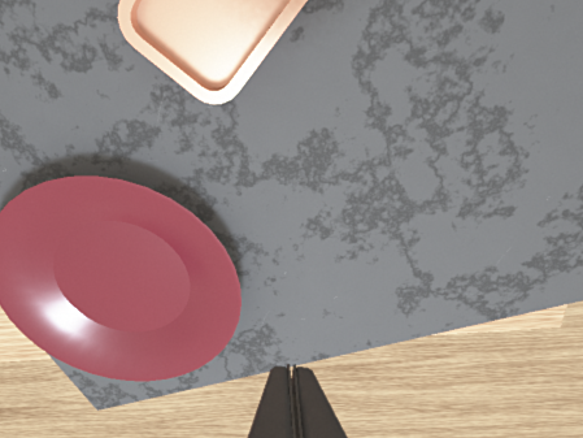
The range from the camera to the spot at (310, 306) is 0.302 m.
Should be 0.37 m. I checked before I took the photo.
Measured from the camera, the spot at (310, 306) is 0.37 m away.
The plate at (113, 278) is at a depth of 0.345 m.
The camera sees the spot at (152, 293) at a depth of 0.353 m.
